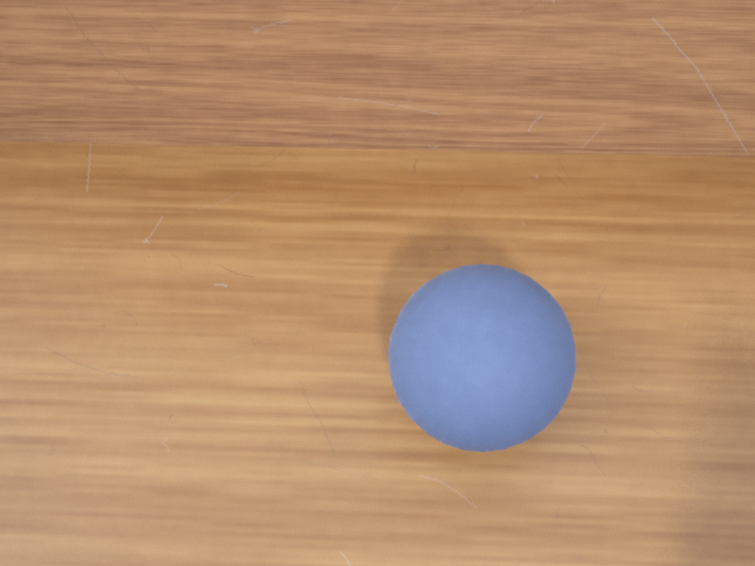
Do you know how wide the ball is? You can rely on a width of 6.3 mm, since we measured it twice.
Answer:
Roughly 6.3 centimetres. The 6.3 mm figure must have the wrong number or unit.
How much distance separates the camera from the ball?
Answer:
24.1 centimetres
